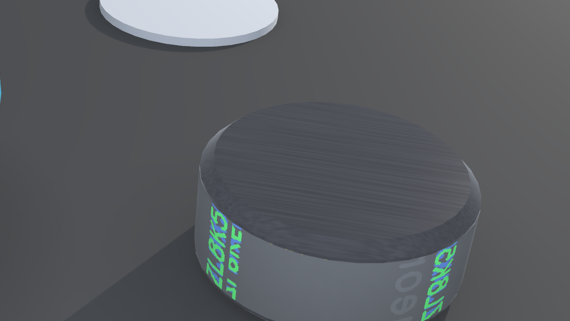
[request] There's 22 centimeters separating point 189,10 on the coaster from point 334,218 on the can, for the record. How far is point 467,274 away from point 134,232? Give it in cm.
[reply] Straight line: 10.7 centimeters.
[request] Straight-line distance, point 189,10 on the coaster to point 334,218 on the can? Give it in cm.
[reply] Based on your figure, 22 centimeters.
